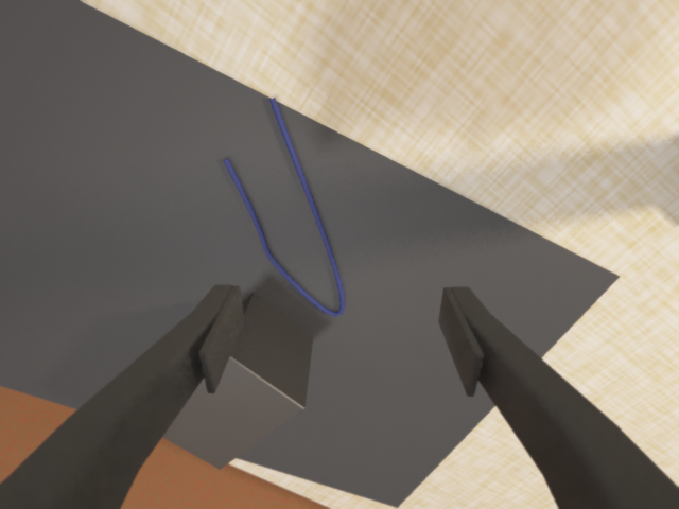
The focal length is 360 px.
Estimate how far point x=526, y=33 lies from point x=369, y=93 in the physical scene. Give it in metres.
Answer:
0.09 m
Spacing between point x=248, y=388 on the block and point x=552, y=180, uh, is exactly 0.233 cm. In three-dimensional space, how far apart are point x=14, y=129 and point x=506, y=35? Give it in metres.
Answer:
Looks like 0.296 m.
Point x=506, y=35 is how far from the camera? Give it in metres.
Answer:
The camera is 0.198 m from point x=506, y=35.
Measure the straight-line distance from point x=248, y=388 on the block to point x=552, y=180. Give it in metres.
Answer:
It looks closer to 0.233 m, so I'd double-check that 0.233 cm.
